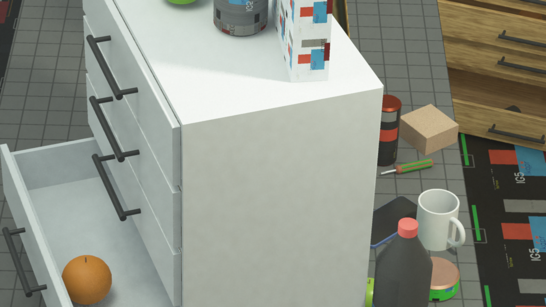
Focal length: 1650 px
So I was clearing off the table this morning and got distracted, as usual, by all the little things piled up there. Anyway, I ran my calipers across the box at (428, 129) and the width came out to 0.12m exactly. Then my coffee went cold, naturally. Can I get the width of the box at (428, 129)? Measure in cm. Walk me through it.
Actual size ~ 12.0 cm (given)
No estimate is needed, so the answer is 12.0 cm.
